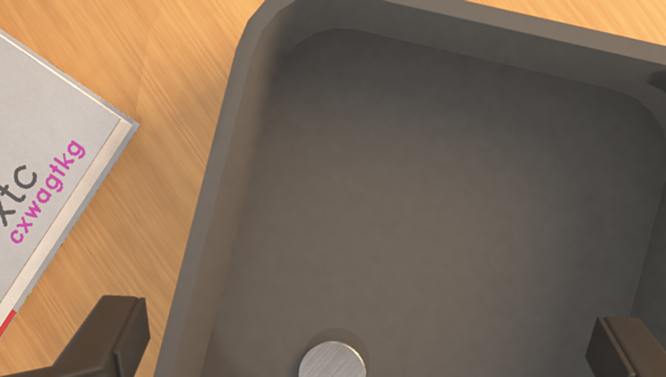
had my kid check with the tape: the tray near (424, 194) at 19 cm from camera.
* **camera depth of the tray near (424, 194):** 19 cm
